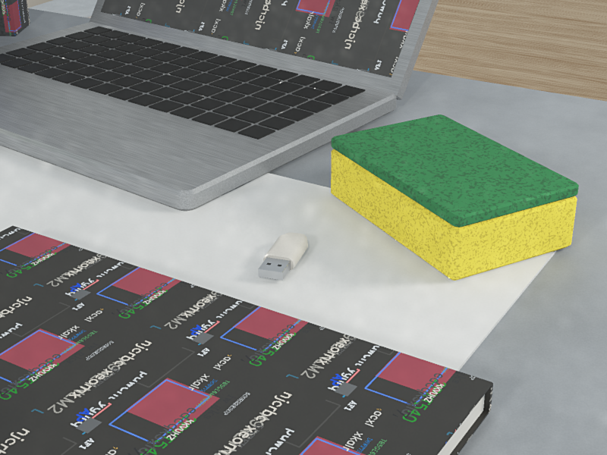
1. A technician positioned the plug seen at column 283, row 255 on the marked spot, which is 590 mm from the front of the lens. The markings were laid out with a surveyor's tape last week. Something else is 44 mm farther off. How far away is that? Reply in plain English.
That comes to 634 mm.
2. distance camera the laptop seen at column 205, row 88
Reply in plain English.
The camera is 841 mm from the laptop seen at column 205, row 88.
